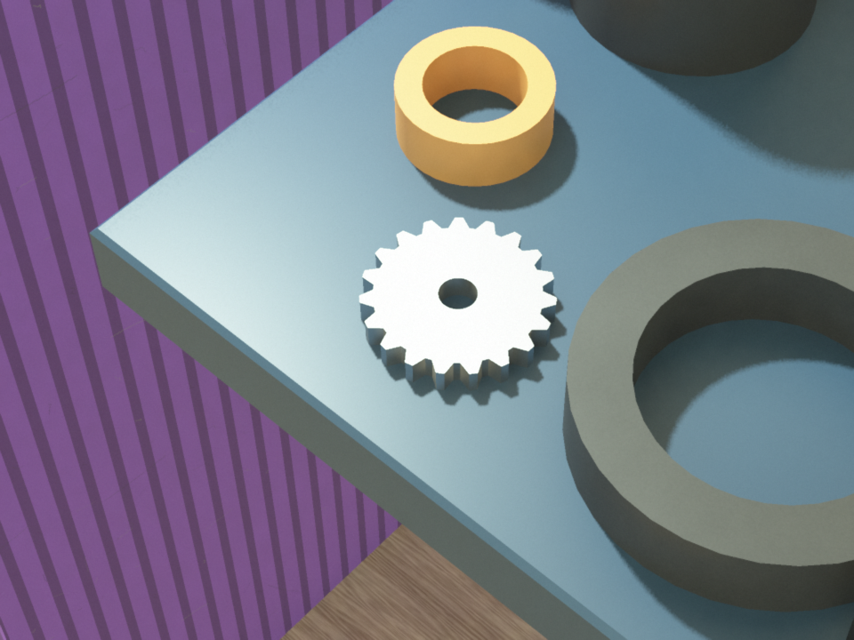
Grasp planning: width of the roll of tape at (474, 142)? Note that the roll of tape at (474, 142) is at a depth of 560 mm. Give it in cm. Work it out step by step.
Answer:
Depth ≈ 56.0 cm (your figure)
Edges: (395, 106), (553, 106)
Size in pixels = 553 - 395 = 158 px
Focal length ≈ 1880 px
Physical size = depth · size in pixels / focal length = 56.0 · 158 / 1880 = 4.7 cm
